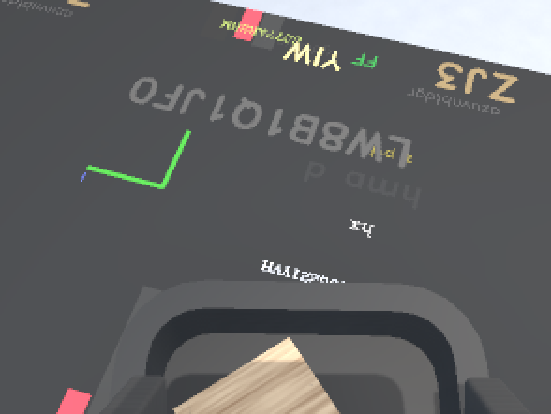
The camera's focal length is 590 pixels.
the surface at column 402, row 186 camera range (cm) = 20.2
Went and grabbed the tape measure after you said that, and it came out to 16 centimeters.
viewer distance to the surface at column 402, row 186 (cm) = 16
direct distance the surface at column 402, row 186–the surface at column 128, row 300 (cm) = 7.7
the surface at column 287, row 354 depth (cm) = 11
